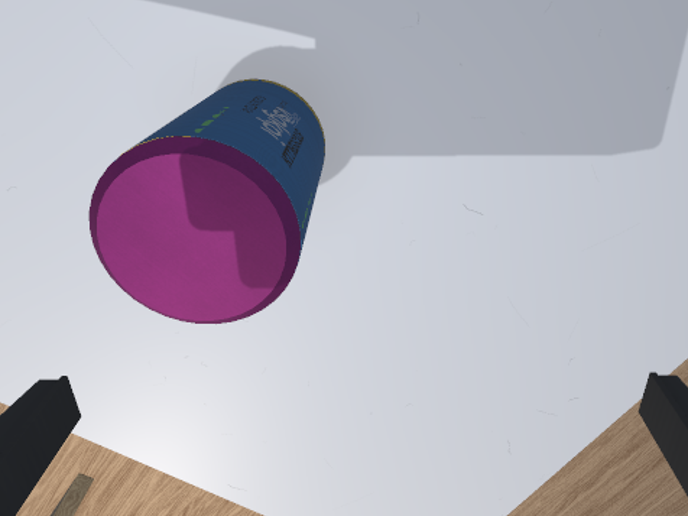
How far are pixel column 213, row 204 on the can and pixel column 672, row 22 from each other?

Roughly 9.3 inches.

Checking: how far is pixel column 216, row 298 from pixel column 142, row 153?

2 inches or so.

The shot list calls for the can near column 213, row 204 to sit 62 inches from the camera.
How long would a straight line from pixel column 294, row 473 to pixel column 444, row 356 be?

I get 5.7 inches.

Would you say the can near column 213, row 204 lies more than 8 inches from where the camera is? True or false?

False

